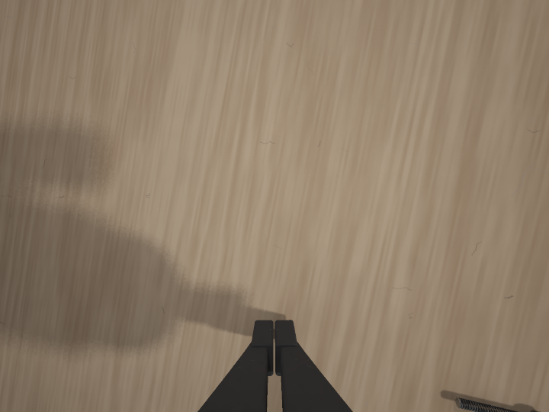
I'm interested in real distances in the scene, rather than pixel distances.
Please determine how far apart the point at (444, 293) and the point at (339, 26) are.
From the point at (444, 293) to the point at (339, 26) it is 13.4 cm.
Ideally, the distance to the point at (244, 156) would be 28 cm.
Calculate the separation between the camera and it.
The range from the camera to the point at (244, 156) is 13.2 cm.
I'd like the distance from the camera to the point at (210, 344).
The depth of the point at (210, 344) is 13.6 cm.
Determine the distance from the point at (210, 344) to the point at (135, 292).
A straight line from the point at (210, 344) to the point at (135, 292) would be 5.2 cm long.
